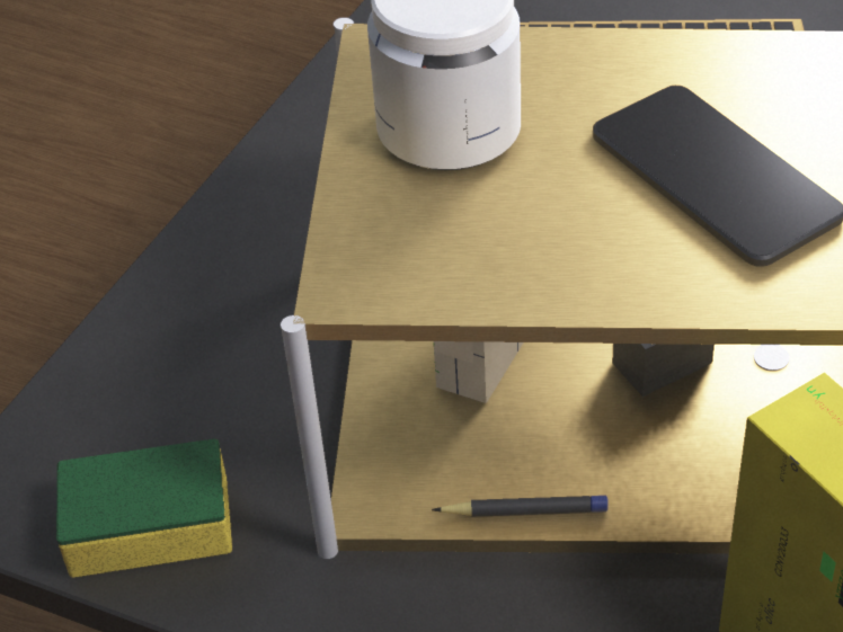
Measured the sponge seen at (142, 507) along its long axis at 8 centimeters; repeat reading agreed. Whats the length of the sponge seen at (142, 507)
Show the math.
Physical size = 8.0 cm (as stated)
There's nothing to calculate: the length is 8.0 cm.
